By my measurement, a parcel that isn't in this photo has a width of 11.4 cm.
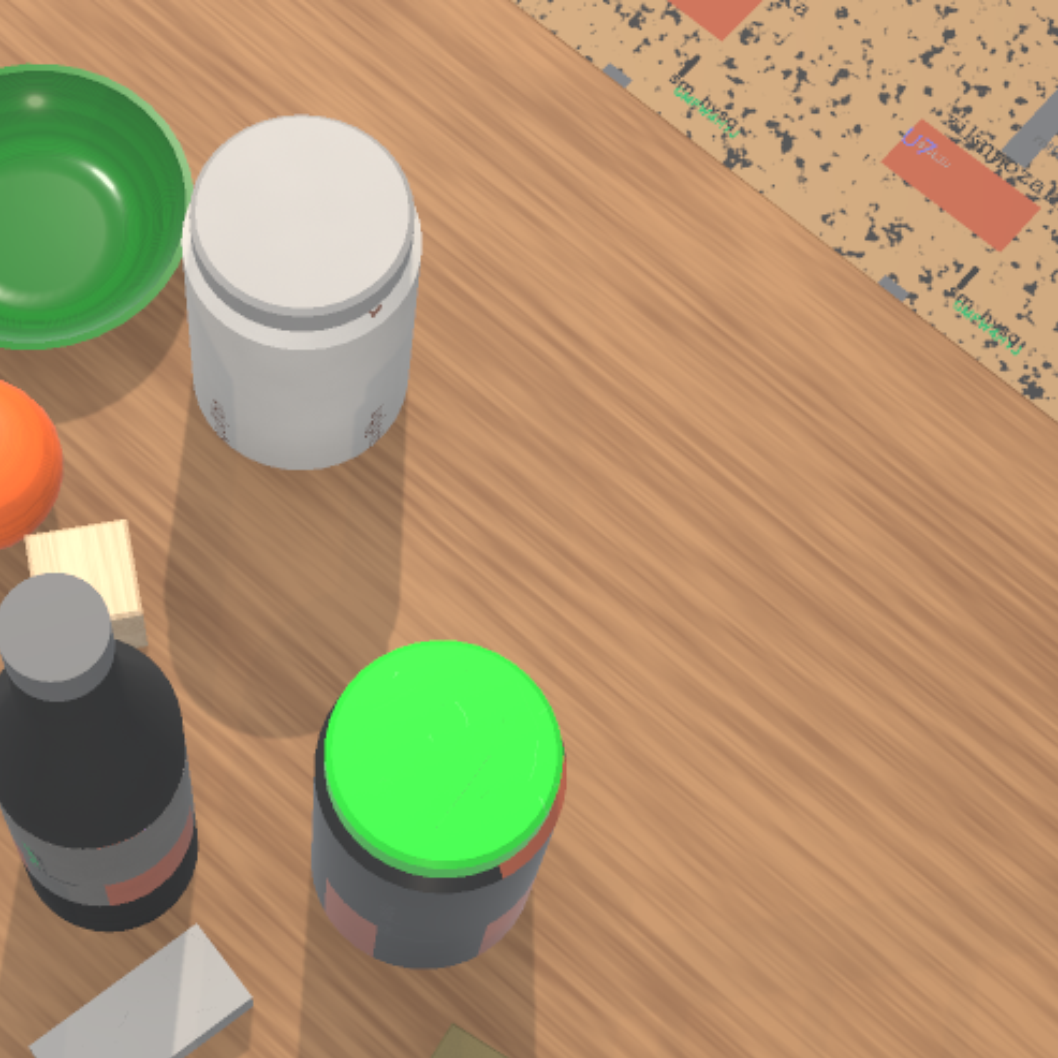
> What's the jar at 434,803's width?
7.4 cm
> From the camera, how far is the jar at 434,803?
75.1 cm
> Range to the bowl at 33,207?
96.1 cm
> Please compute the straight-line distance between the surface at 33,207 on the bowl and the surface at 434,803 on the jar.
32.8 cm
